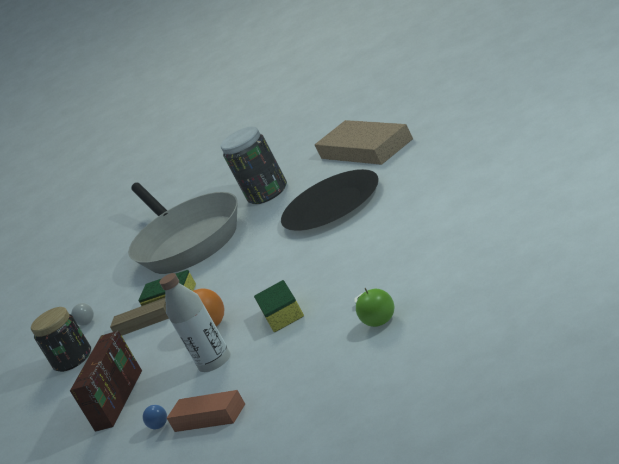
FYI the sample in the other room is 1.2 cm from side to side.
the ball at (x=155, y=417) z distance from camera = 264 cm.
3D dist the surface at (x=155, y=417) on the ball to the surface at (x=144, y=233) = 74 cm.
